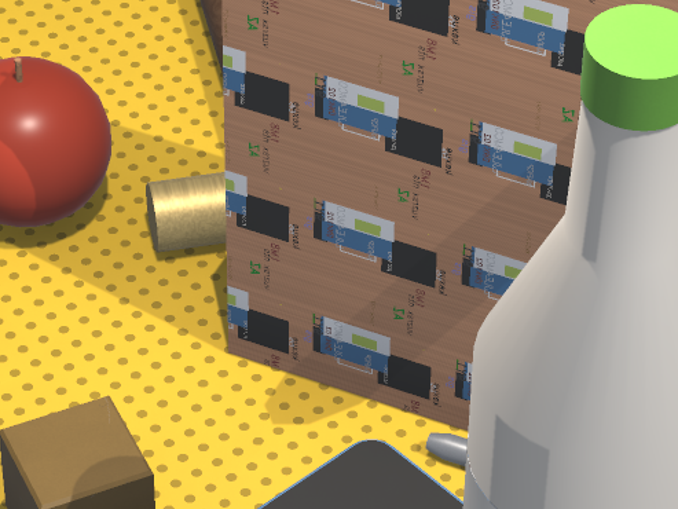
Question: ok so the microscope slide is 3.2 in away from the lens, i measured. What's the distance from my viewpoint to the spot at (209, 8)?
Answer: About 46.6 in

